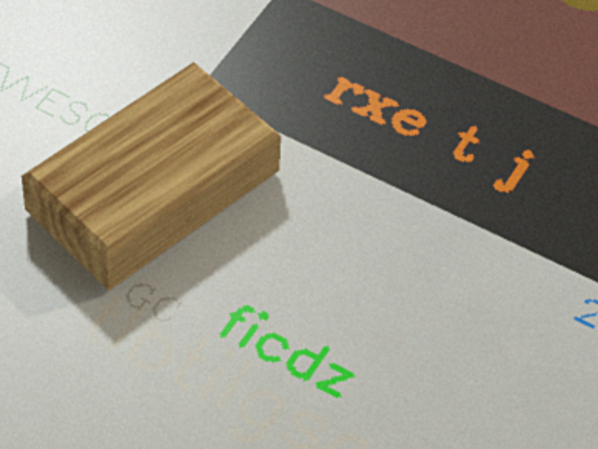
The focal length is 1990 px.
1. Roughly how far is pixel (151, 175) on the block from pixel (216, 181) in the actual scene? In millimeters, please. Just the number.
15
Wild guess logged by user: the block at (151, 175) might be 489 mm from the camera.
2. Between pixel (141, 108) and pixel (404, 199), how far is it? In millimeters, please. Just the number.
66
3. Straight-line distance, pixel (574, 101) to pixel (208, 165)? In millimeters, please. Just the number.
98
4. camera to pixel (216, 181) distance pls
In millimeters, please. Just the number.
459
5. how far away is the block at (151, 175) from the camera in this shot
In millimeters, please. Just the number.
457
